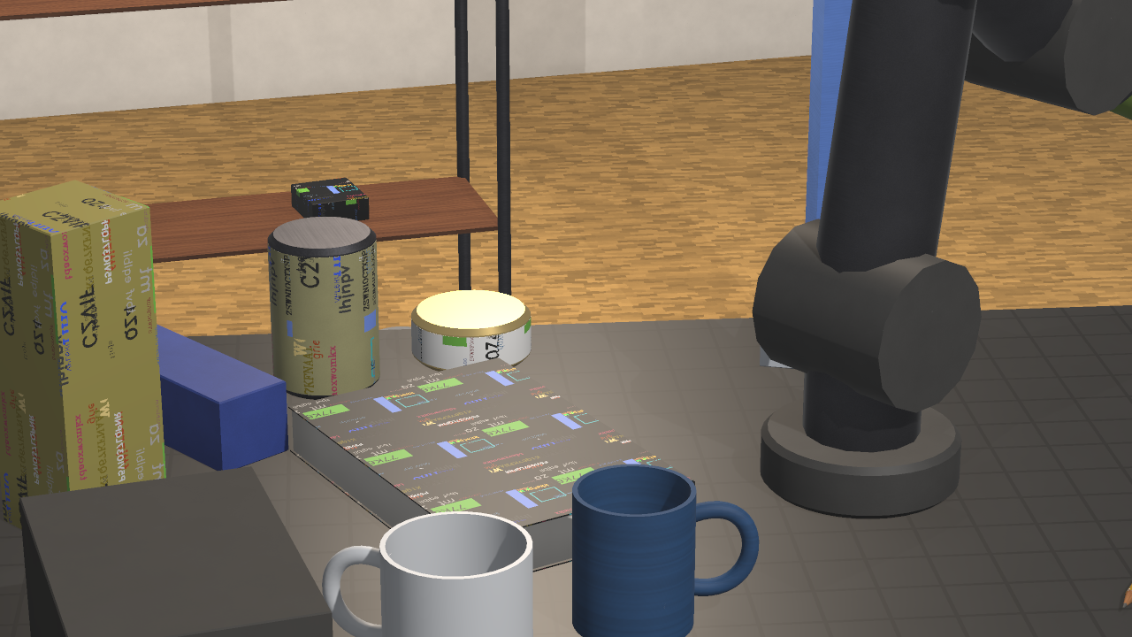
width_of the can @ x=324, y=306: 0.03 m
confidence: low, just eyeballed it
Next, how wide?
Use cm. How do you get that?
Distance from the camera: about 176.9 cm
Opposite edges: (271, 309), (378, 306)
Apparent size = sqrt((378 - 271)^2 + (309 - 306)^2) = 107 px
Focal length: about 2600 px
Physical size = distance from the camera * apparent size / focal length = 176.9 * 107 / 2600 = 7.3 cm
